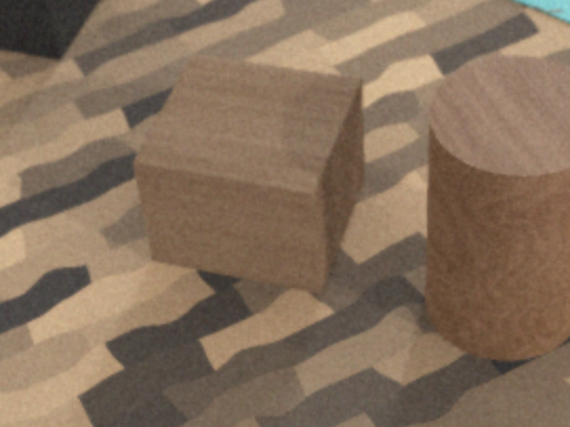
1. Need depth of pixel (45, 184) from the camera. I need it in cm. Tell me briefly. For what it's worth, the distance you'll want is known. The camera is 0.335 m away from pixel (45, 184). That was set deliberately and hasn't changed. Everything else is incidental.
33.5 centimeters, as you mentioned.
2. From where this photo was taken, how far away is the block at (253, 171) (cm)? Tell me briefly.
28.8 centimeters.
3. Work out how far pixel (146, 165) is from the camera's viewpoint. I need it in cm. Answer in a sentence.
It's 29.1 centimeters away.
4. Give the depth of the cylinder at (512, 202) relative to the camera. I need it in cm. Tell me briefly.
25.5 centimeters from the camera.
